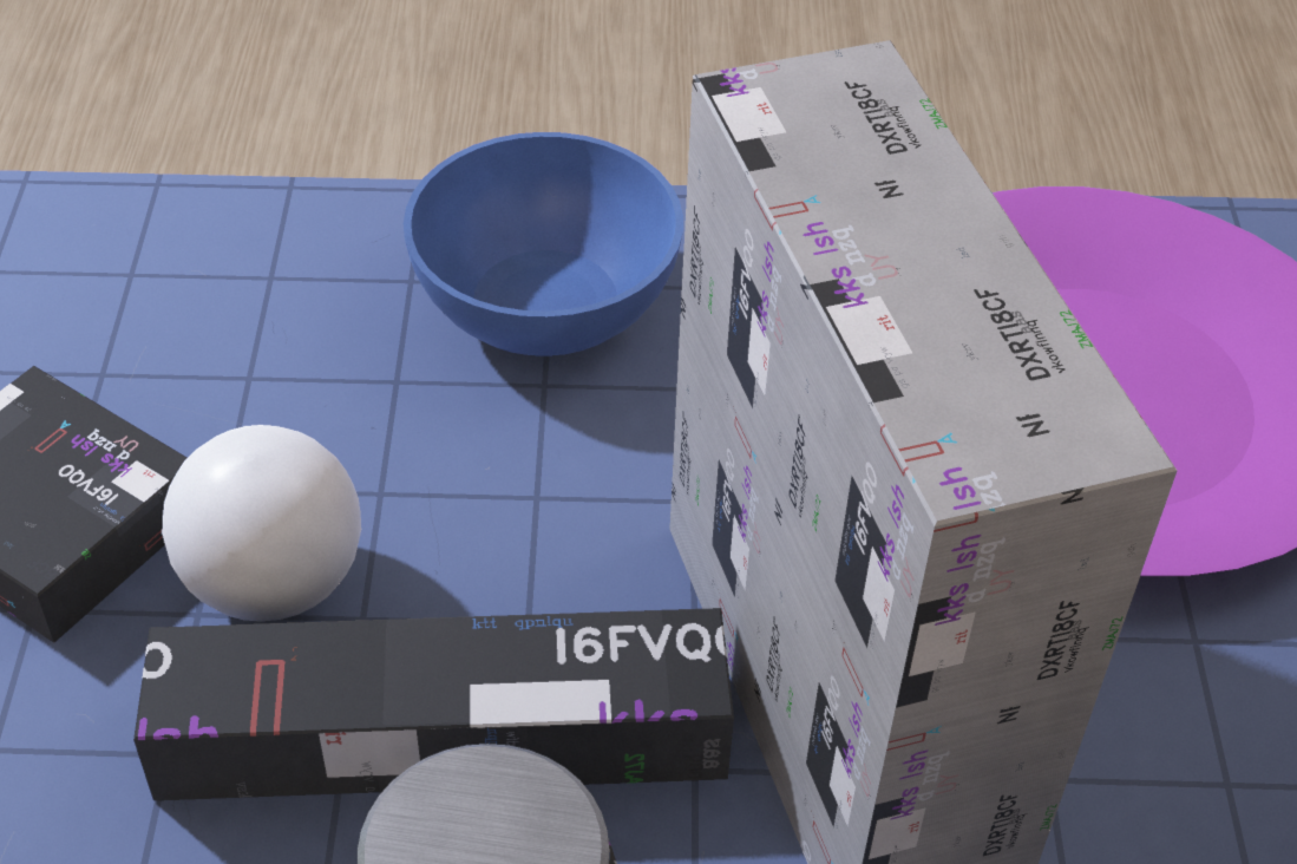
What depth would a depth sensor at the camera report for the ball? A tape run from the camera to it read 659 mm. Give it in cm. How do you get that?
Depth ≈ 65.9 cm (given)
So the depth is 65.9 cm.
